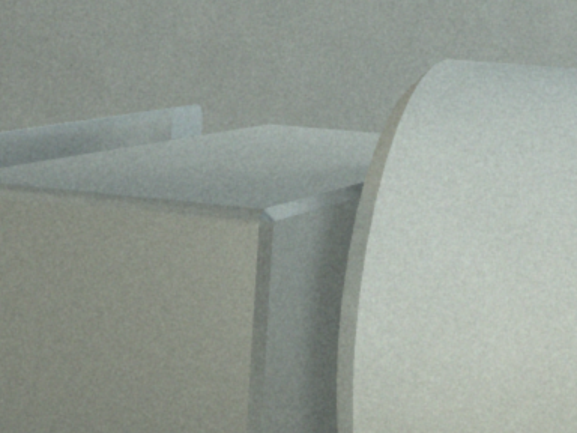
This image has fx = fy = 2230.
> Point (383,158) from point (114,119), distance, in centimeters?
8.2
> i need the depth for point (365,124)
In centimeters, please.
253.4
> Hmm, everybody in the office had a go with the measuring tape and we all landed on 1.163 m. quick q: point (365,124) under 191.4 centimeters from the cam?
yes
